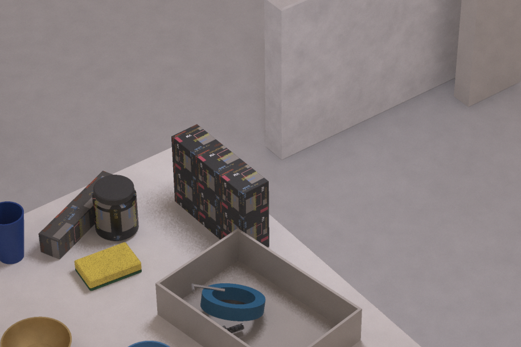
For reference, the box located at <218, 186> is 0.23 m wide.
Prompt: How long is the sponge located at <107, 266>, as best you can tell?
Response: approximately 0.1 m

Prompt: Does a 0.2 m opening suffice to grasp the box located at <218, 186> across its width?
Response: no

